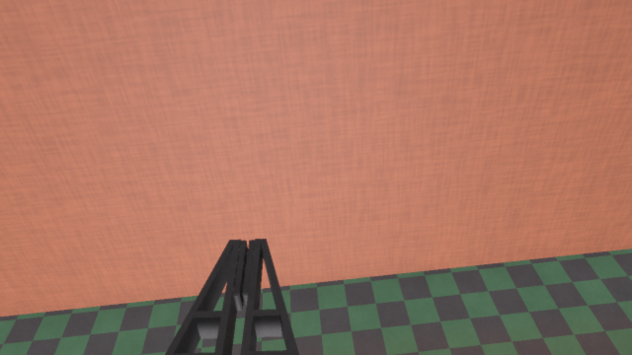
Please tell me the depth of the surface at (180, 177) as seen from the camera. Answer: 47.8 centimeters.
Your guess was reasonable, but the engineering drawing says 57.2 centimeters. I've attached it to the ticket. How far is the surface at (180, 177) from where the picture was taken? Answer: 57.2 centimeters.
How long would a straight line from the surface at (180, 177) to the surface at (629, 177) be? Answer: 60.2 centimeters.
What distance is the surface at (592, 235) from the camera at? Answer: 69.4 centimeters.
